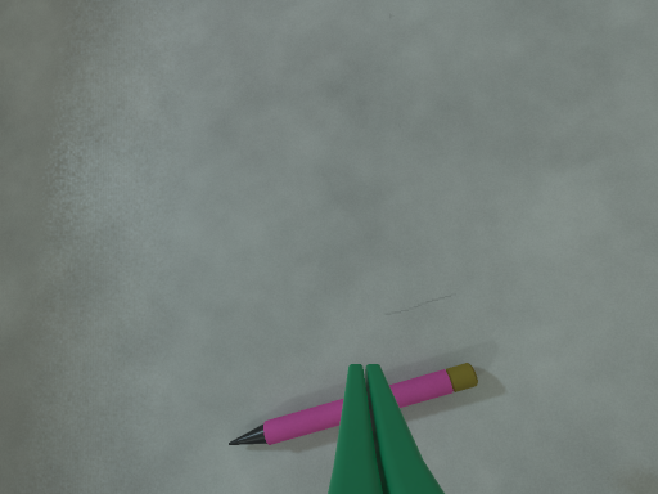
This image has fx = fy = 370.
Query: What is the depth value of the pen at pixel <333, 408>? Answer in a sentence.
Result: The pen at pixel <333, 408> has a depth from the camera of 16.7 centimetres.
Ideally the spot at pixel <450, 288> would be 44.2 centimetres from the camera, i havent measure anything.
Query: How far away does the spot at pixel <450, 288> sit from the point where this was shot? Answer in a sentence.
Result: The z-distance from the camera to the spot at pixel <450, 288> is 18 centimetres.
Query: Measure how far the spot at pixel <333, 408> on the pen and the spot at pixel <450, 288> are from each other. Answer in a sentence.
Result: In the real scene, the spot at pixel <333, 408> on the pen and the spot at pixel <450, 288> are separated by 7.8 centimetres, point to point.
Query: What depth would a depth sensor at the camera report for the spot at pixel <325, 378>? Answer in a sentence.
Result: The spot at pixel <325, 378> sits 17.9 centimetres from the camera.
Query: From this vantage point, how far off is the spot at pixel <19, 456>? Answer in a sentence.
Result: The z-distance from the camera to the spot at pixel <19, 456> is 18.8 centimetres.
